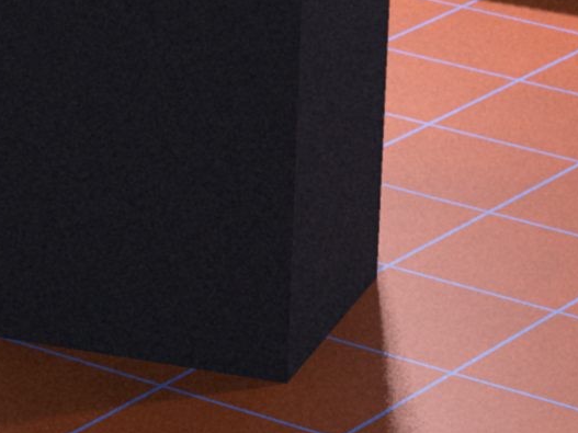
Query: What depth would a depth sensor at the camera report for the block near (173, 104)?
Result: around 0.761 m
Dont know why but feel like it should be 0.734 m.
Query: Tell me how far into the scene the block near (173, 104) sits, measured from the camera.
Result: around 0.761 m
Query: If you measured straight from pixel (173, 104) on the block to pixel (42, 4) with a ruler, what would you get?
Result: around 0.032 m
